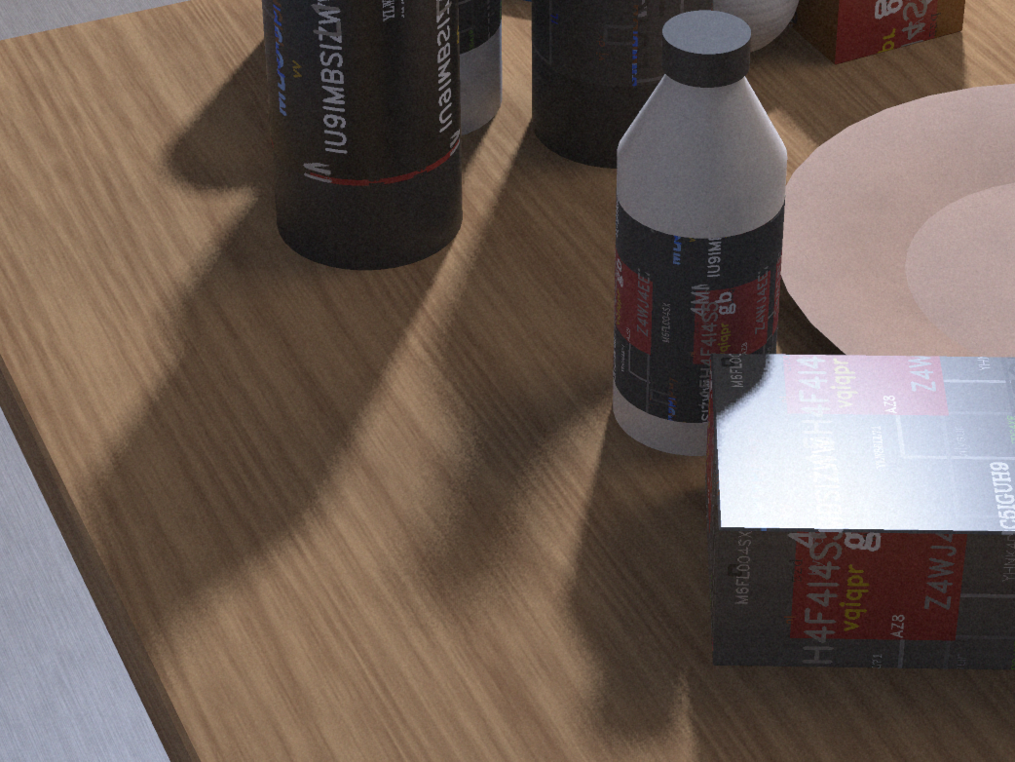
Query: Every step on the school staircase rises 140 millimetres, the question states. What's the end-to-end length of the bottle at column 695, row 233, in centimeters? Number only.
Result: 16.5
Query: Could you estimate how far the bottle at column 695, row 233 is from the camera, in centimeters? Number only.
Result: 96
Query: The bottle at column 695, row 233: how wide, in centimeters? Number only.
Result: 5.8
